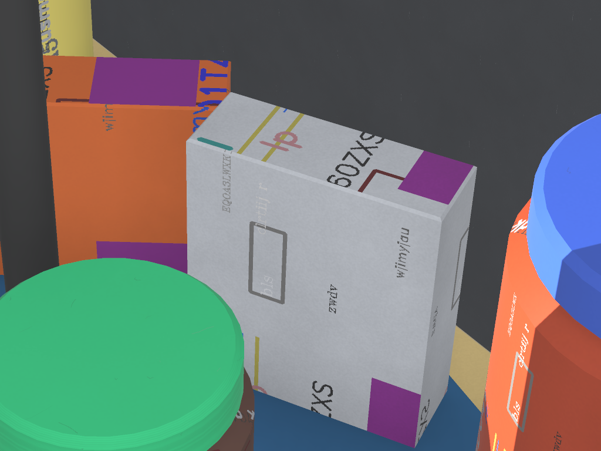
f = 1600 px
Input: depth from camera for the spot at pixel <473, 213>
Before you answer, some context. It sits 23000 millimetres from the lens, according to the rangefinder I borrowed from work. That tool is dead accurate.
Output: That 23000 millimetres doesn't fit this picture. I'd estimate 993 millimetres.
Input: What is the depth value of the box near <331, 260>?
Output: 444 millimetres.
